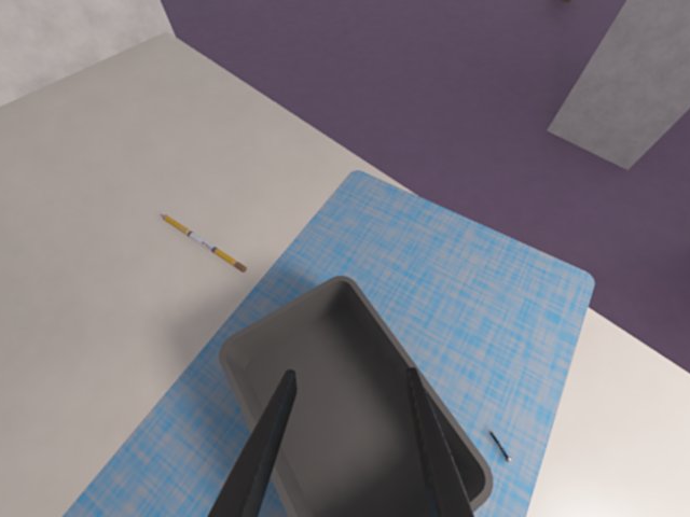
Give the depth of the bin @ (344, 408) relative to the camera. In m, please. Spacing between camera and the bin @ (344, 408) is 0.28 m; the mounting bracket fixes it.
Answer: 0.28 m
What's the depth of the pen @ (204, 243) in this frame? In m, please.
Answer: 0.36 m
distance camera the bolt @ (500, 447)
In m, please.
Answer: 0.26 m
